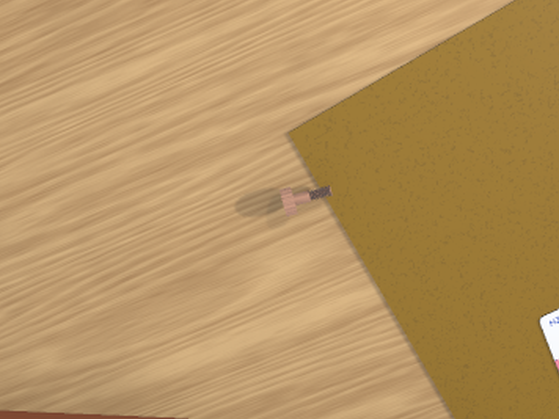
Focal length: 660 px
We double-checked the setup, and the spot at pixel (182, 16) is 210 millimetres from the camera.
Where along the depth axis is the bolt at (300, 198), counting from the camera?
Roughly 225 millimetres.
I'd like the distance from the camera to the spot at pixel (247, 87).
Roughly 219 millimetres.
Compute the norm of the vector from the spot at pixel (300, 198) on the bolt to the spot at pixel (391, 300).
Roughly 56 millimetres.
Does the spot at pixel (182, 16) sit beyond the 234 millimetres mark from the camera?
Nope.
